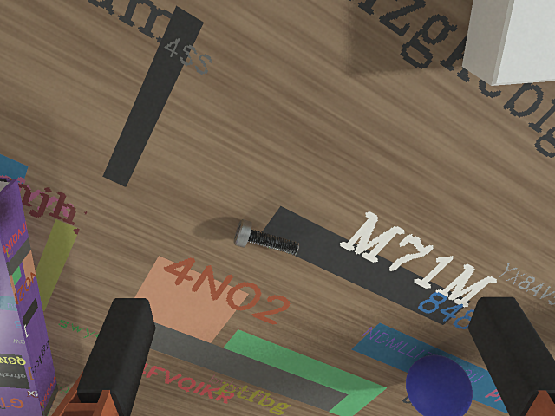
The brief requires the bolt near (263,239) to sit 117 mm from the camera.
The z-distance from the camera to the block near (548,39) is 159 mm.
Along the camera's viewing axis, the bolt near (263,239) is 233 mm out.
